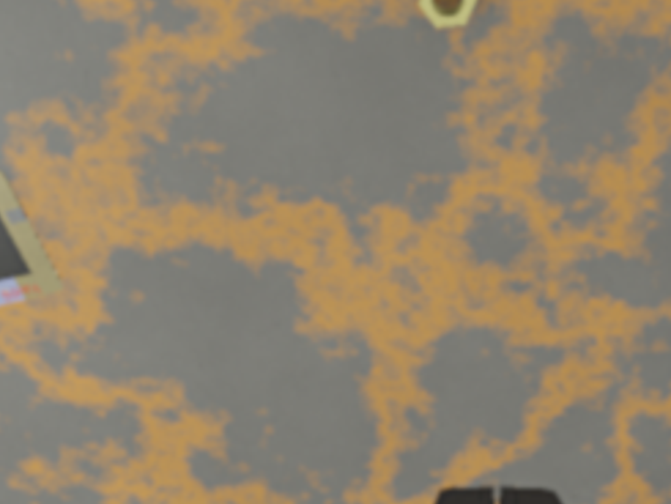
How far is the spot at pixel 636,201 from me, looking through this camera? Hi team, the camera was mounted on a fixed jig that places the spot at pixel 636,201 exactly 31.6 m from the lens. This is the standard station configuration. 31.6 m can't be right. It looks like about 31.6 cm.
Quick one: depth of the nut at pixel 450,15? 28.3 cm
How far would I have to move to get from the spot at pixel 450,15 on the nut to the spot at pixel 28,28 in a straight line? 14.1 cm
